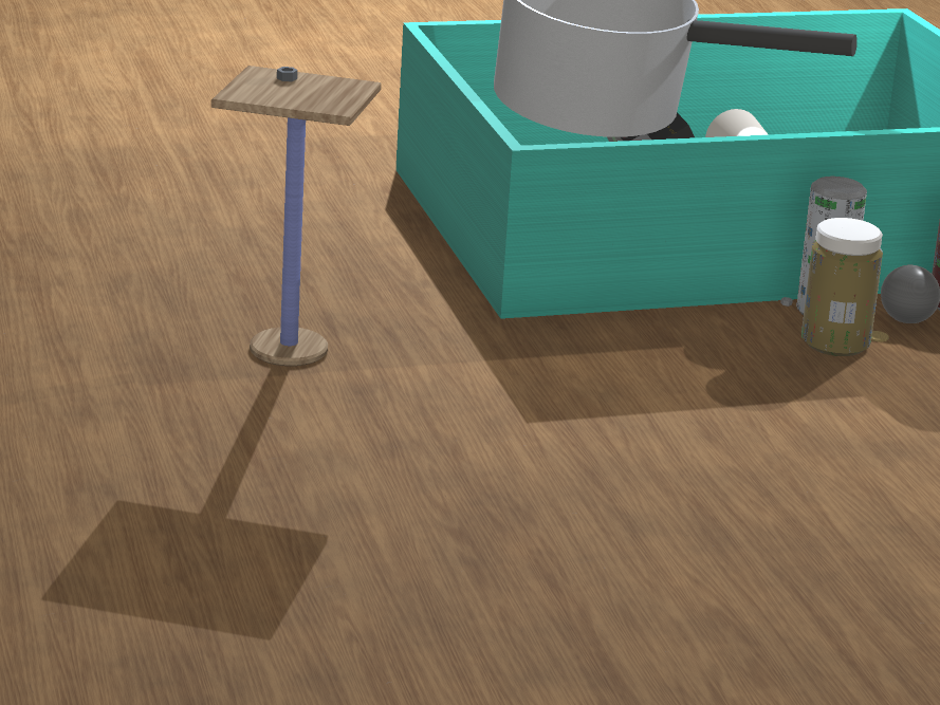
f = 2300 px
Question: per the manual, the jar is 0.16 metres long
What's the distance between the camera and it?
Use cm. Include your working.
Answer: True size = 16.0 cm, as given
Opposite edges: (833, 355), (851, 219)
Size in pixels = sqrt((851 - 833)**2 + (355 - 219)**2) = 137 px
Distance from the camera = focal length * true size / size in pixels = 2300 * 16.0 / 137 = 268.6 cm
